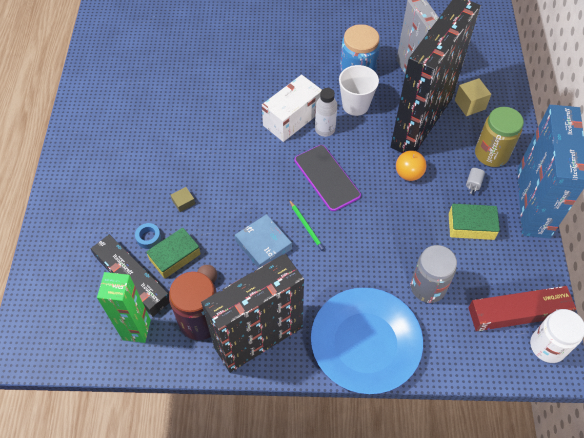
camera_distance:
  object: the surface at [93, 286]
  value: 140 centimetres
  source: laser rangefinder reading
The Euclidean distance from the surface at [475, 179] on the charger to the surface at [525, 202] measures 11.7 centimetres.
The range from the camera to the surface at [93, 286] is 140 centimetres.
